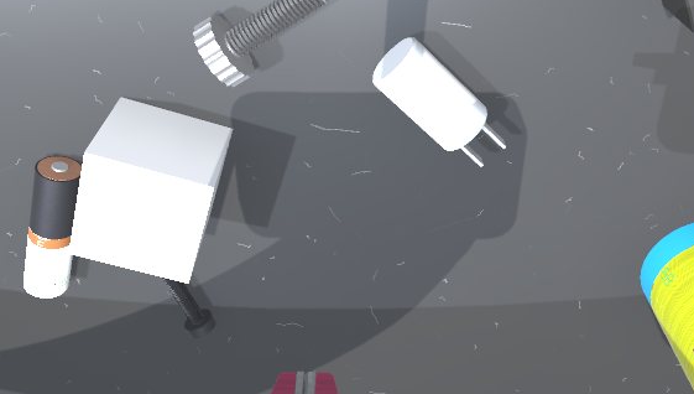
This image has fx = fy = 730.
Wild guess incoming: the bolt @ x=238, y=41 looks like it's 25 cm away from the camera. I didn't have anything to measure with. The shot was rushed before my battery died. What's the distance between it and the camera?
Close to 28.6 cm.
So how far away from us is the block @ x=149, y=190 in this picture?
I'd estimate 28.7 cm.
